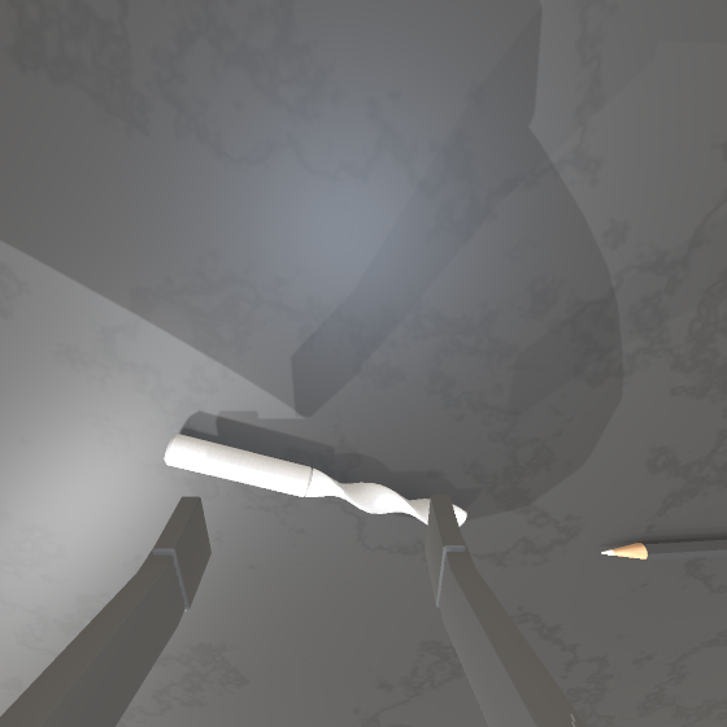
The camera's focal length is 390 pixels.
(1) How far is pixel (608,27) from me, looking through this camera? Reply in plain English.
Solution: It's roughly 9.4 cm from the lens.
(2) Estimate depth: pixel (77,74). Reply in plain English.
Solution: 9.5 cm or so.
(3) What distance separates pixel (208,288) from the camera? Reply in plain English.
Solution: I'd estimate 11.7 cm.
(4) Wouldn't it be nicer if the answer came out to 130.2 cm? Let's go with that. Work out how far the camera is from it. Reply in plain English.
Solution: Roughly 11.7 cm.
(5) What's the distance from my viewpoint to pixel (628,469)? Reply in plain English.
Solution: Roughly 15 cm from the viewpoint.
